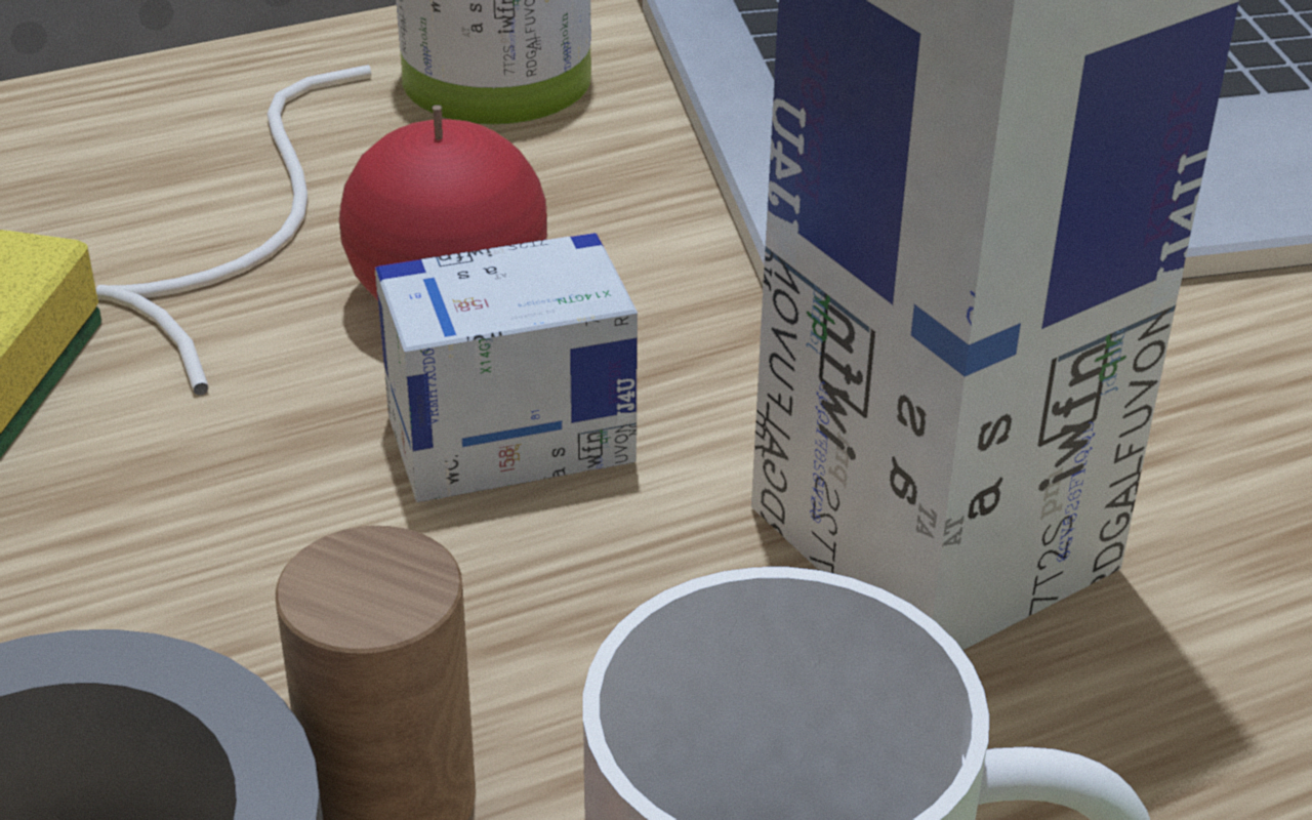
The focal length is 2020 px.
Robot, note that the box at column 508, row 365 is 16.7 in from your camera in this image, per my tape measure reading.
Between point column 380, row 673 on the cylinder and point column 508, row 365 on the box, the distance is 4.2 in.
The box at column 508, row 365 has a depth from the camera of 16.7 in.
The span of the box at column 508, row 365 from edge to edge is 2.2 in.
